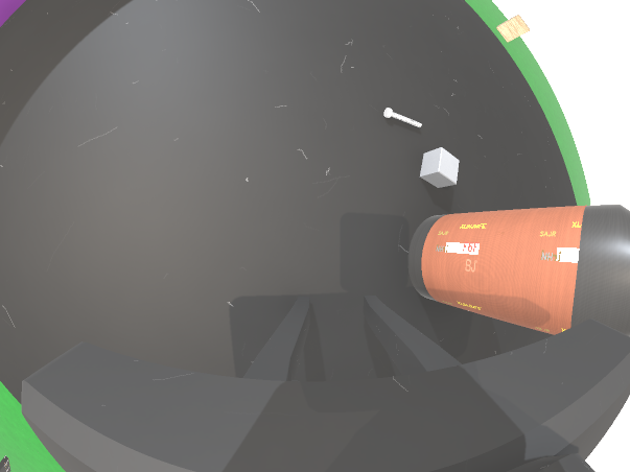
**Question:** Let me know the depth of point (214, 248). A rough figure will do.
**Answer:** 0.13 m

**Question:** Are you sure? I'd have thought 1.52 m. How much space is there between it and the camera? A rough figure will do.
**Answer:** 0.13 m

